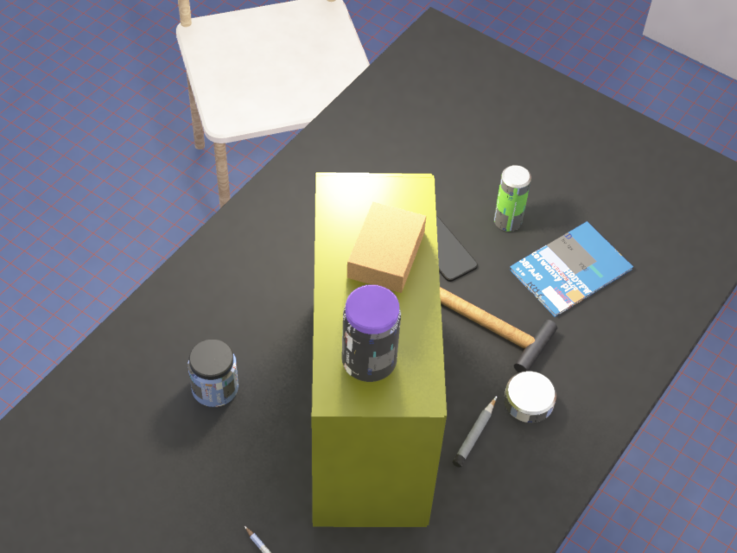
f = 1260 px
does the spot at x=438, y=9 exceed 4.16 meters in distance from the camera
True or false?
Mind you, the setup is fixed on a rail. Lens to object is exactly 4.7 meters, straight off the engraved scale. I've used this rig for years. true
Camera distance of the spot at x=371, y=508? ~2.33 meters
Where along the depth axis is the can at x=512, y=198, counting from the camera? ~2.72 meters
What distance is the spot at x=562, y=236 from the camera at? ~2.81 meters
